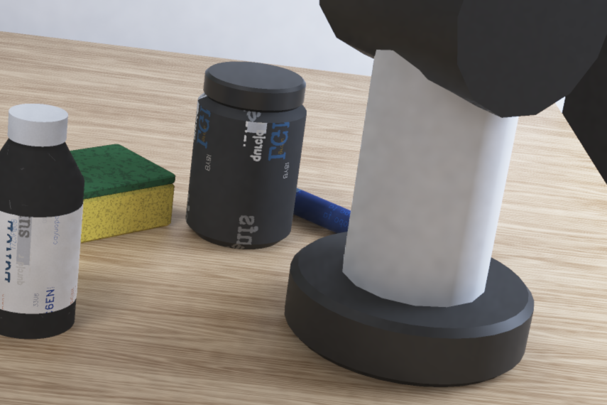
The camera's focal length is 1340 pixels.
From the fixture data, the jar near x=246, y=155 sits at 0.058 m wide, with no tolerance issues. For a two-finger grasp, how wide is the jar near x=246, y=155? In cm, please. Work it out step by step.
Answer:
Actual size = 5.8 cm (as stated)
No estimate is needed, so the answer is 5.8 cm.
